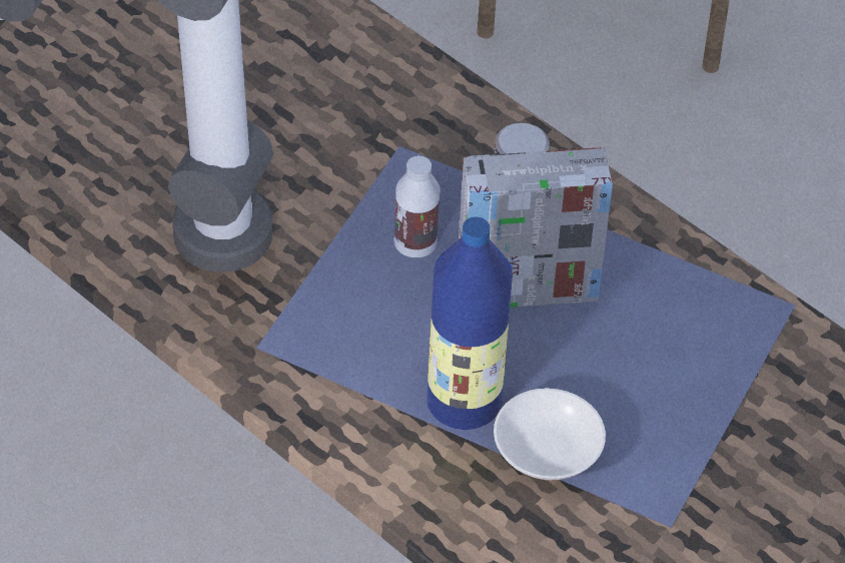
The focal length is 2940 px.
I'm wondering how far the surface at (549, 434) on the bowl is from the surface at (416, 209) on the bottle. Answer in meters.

0.32

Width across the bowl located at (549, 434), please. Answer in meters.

0.13

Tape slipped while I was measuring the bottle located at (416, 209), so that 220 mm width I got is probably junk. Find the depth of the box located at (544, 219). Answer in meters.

3.43

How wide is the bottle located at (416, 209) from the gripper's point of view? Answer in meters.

0.05

